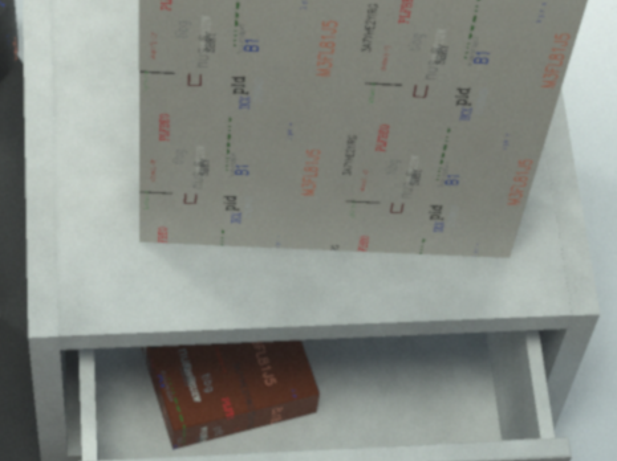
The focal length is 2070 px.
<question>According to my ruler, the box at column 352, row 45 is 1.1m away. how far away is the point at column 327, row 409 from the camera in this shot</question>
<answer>It's 1.416m away.</answer>
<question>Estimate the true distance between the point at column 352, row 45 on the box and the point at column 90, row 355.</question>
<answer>I get 0.304m.</answer>
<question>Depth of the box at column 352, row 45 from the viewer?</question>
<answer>It's 1.1m, as stated.</answer>
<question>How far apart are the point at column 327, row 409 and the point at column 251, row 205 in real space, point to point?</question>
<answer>Straight line: 0.228m.</answer>
